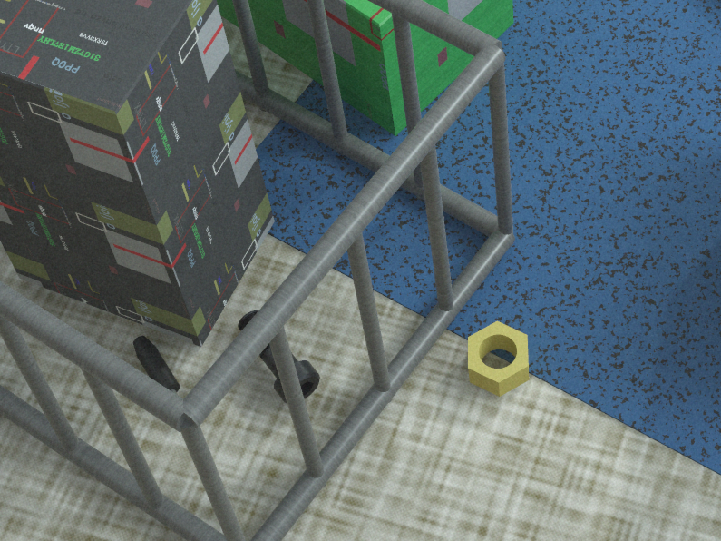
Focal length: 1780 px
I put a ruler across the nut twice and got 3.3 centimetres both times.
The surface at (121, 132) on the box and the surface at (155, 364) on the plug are 20.4 centimetres apart.
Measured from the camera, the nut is 99.5 centimetres away.
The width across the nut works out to 3.3 centimetres.
